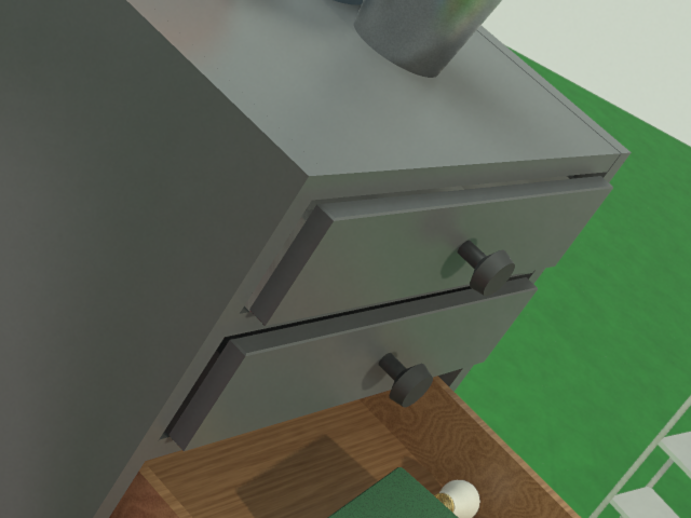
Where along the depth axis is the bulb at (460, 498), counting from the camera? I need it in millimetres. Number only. 982
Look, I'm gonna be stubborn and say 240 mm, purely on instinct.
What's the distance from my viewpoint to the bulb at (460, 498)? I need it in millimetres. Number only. 982
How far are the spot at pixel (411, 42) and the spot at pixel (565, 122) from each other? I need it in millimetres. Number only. 142
